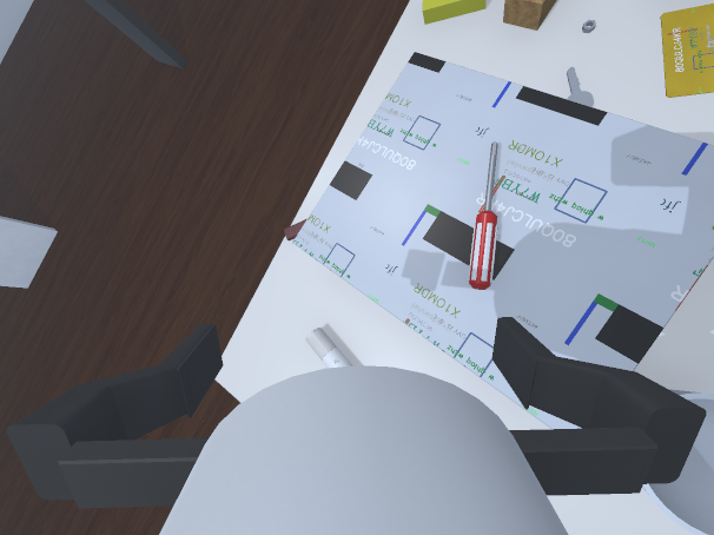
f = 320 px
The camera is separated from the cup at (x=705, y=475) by 20.2 centimeters.
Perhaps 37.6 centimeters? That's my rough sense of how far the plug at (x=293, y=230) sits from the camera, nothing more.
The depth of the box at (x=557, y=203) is 21.7 centimeters.
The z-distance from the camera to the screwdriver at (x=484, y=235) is 21.6 centimeters.
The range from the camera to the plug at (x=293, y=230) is 37.8 centimeters.
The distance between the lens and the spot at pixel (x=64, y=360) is 186.2 centimeters.
